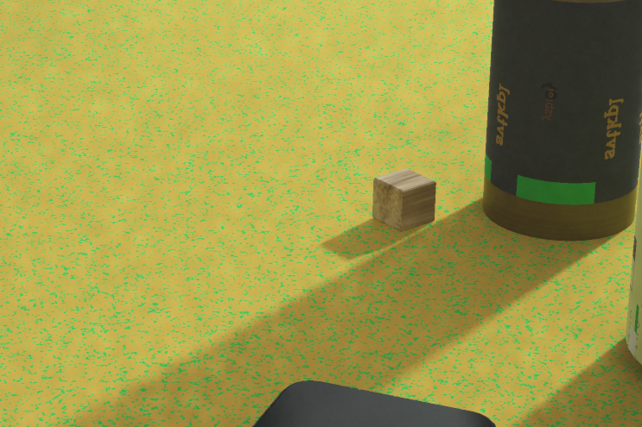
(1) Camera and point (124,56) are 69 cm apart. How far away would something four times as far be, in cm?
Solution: 276
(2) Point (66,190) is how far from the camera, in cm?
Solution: 58.3
